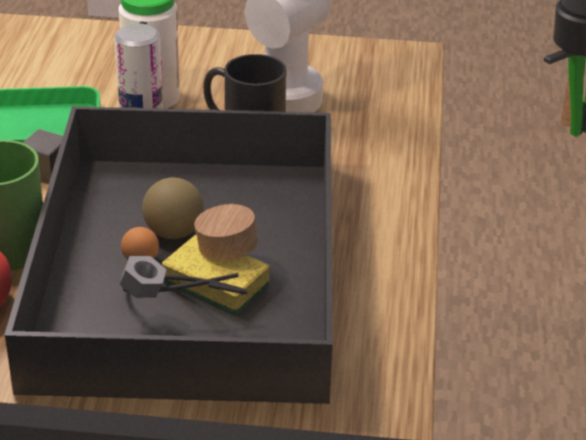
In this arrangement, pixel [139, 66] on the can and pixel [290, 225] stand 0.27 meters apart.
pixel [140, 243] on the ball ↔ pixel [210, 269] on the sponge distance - 0.08 meters.
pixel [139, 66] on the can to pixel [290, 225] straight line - 0.27 meters.
